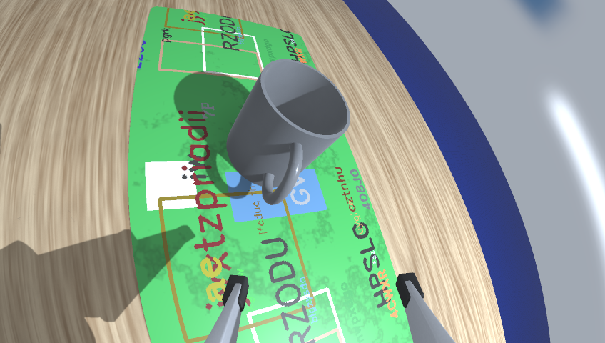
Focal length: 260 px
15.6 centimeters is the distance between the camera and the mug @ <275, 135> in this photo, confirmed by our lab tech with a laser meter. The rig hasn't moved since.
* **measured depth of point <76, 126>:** 14.1 centimeters.
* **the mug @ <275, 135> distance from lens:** 15.6 centimeters.
